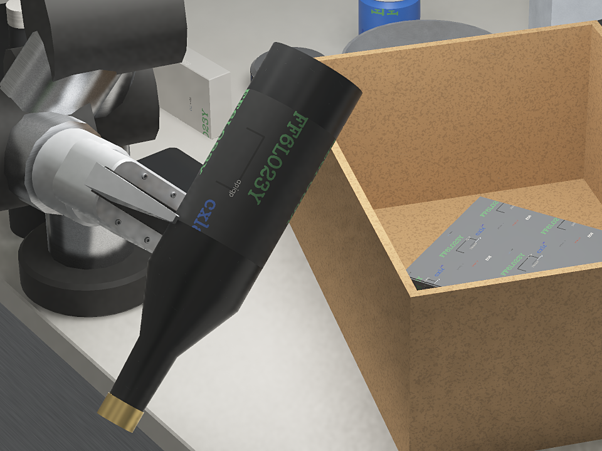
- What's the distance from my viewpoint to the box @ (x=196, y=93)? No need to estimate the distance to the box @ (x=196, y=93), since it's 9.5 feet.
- According to the information above, 9.5 feet.
